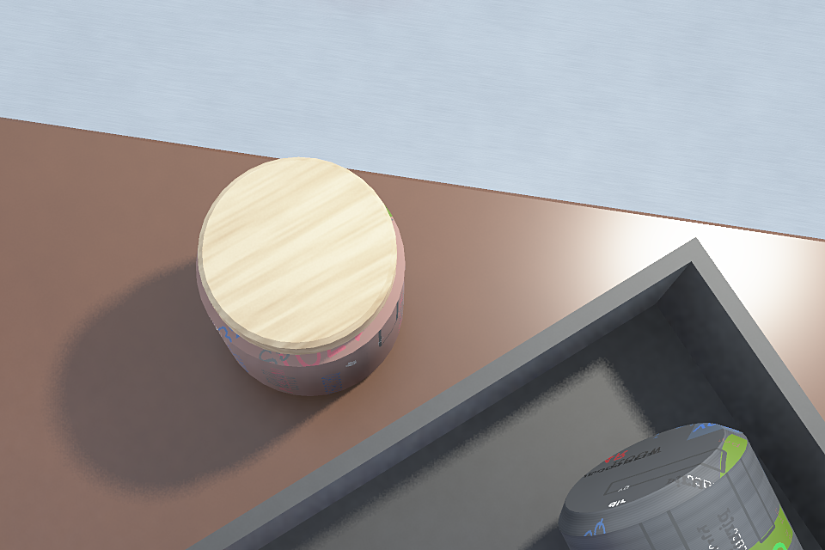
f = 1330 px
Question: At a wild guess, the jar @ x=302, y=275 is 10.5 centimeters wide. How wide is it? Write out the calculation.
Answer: Distance ≈ 49.8 cm
Edges: (196, 272), (404, 280)
Size in the image = √((404 − 196)² + (280 − 272)²) = 208 px
Real size = distance × size in the image / focal length = 49.8 × 208 / 1330 = 7.8 cm
